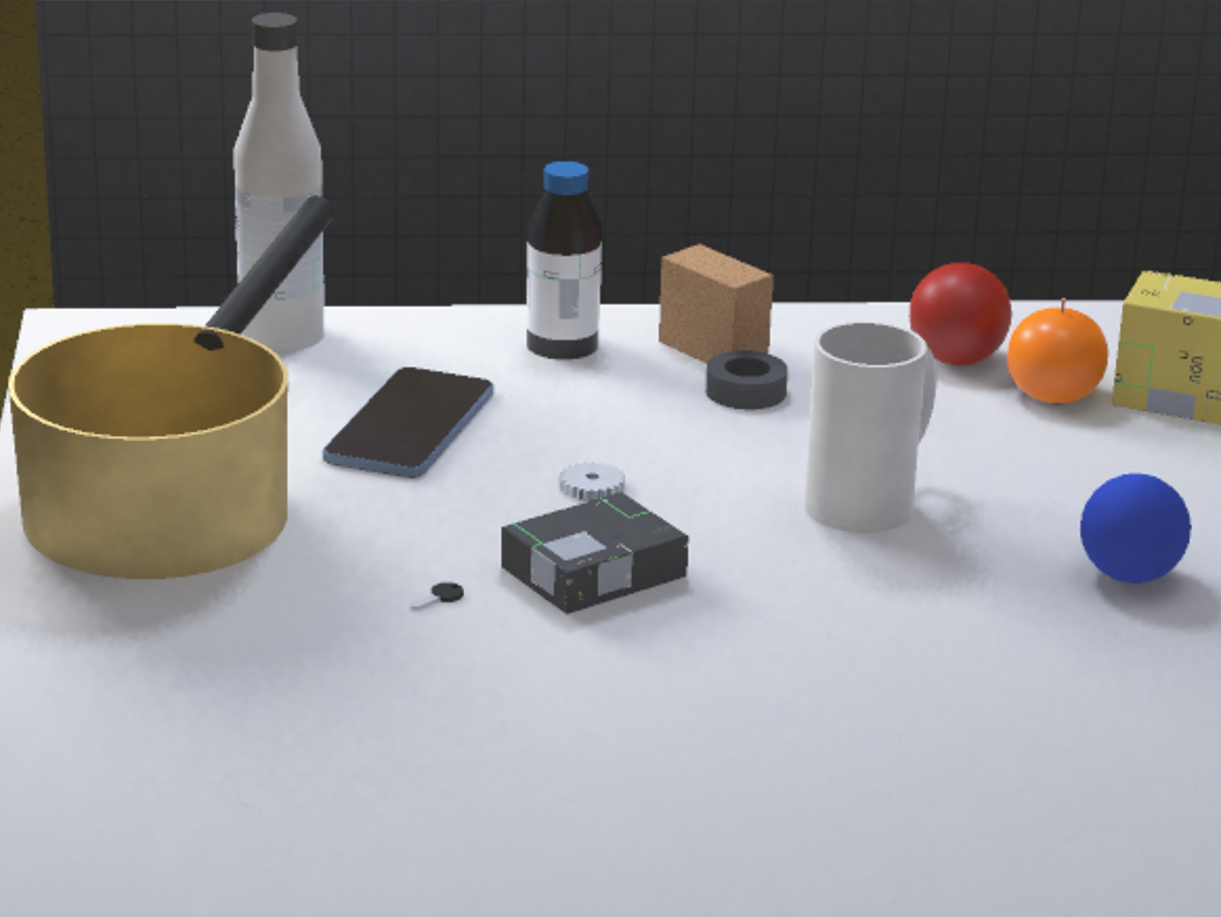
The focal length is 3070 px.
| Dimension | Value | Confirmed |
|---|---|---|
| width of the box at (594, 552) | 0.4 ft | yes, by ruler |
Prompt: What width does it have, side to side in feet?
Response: 0.4 ft.

